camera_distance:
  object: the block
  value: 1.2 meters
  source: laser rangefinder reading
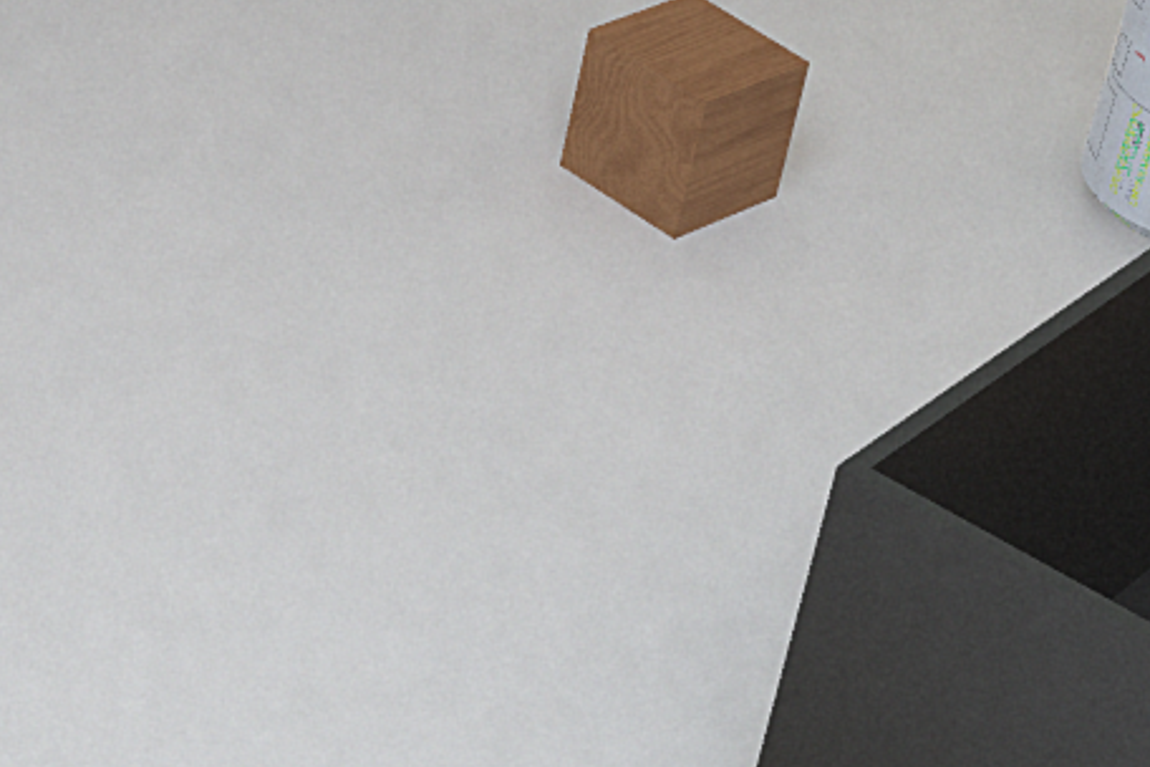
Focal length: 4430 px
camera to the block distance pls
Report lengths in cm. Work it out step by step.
Distance ≈ 120.0 cm (given)
Answer: 120.0 cm
